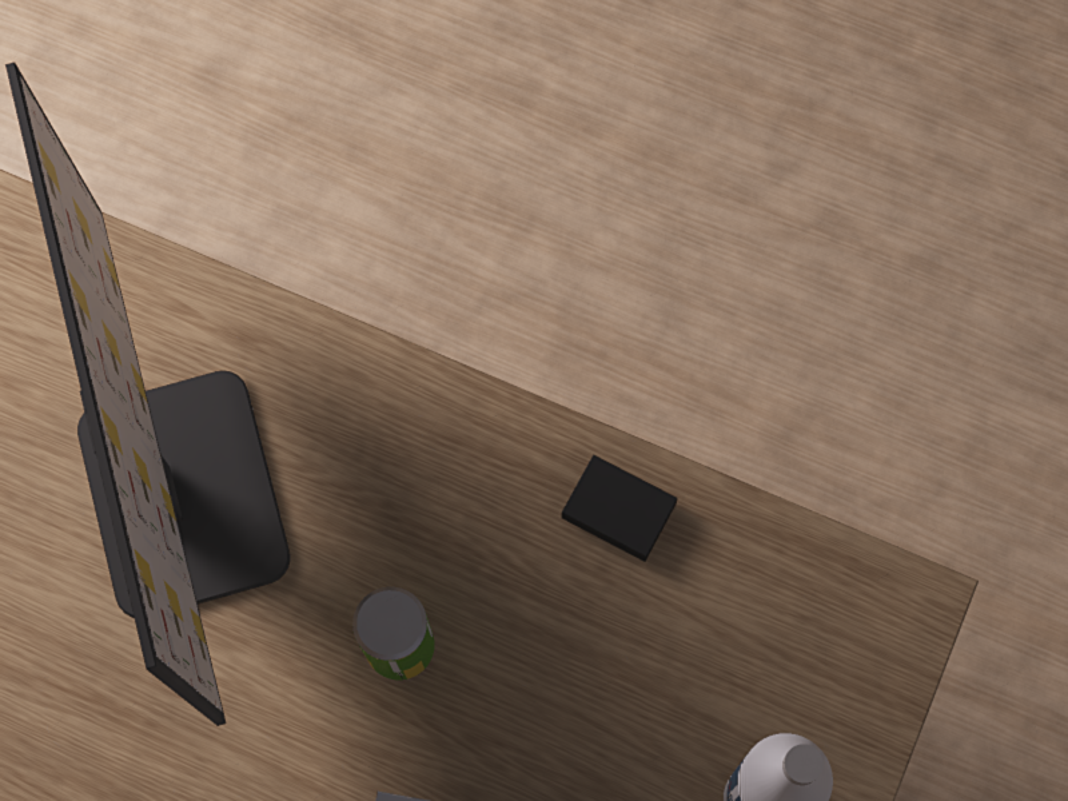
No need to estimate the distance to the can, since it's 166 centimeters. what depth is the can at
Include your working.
Distance from the camera = 166.0 cm (as stated)
No estimate is needed, so the answer is 166.0 cm.
